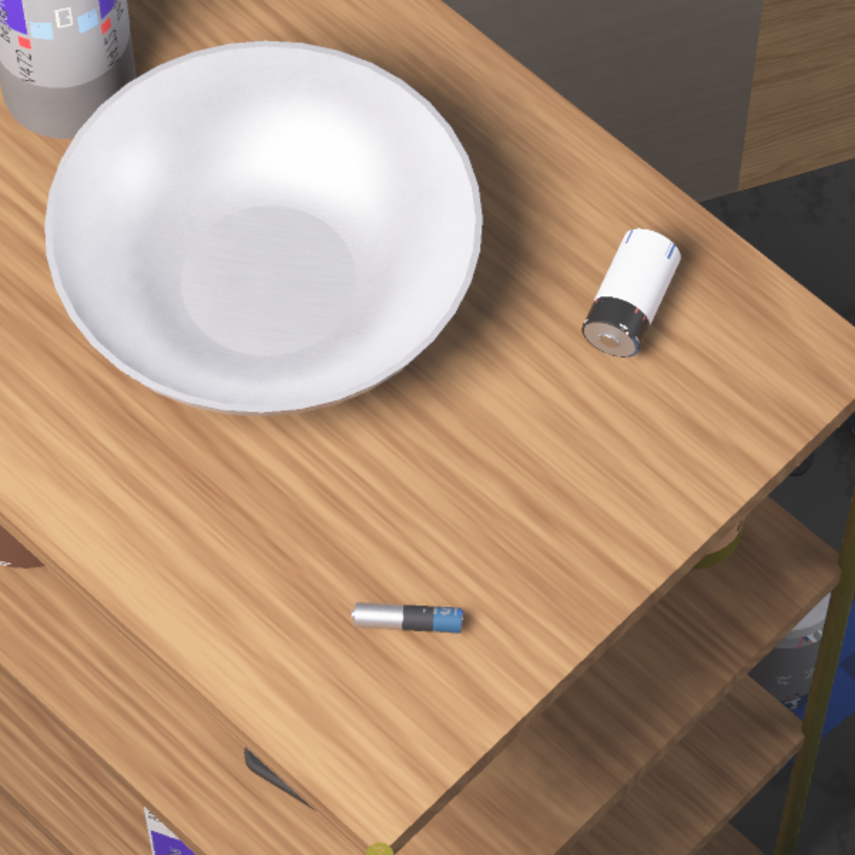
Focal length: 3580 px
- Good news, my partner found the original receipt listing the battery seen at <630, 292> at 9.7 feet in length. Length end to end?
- I think there's been a mix-up: it looks like 0.2 feet, not 9.7 feet.
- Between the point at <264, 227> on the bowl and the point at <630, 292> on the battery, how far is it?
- About 0.5 feet apart.
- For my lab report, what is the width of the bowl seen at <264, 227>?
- 0.6 feet or so.
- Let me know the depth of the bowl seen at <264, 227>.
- I'd say 5.1 feet.
